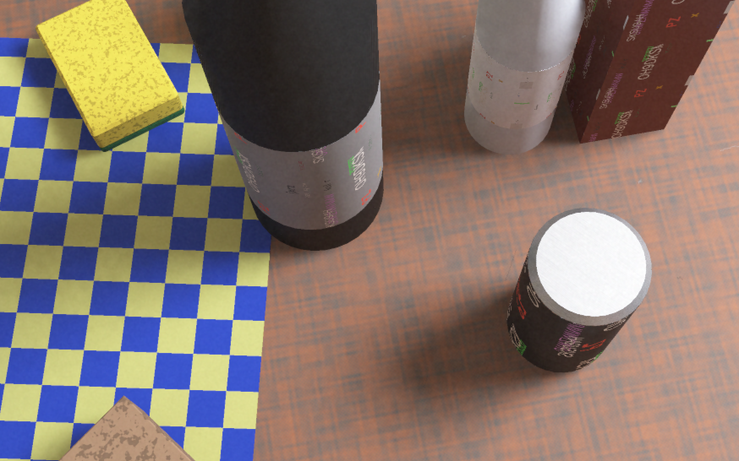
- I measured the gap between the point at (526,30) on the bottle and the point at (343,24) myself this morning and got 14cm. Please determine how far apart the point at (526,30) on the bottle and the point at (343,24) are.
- 14cm.
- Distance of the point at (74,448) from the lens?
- 58.1cm.
